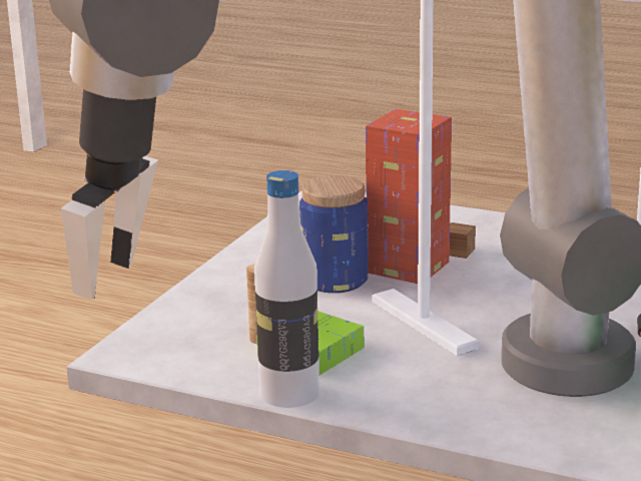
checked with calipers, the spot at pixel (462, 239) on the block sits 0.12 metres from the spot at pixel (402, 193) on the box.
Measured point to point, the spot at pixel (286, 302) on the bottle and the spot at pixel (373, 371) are 0.14 metres apart.
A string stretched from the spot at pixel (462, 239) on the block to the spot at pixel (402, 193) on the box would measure 0.12 metres.
